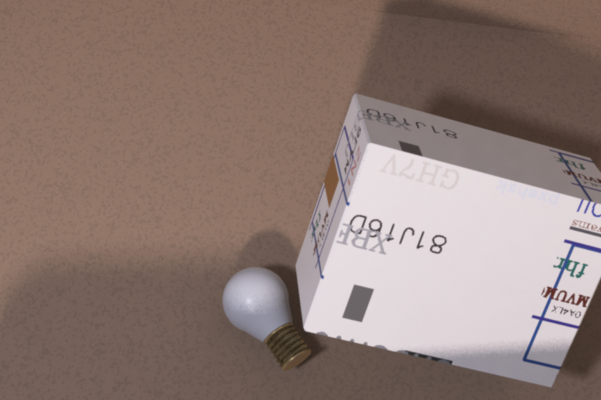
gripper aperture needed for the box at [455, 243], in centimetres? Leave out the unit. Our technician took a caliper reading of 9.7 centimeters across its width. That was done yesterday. 9.7
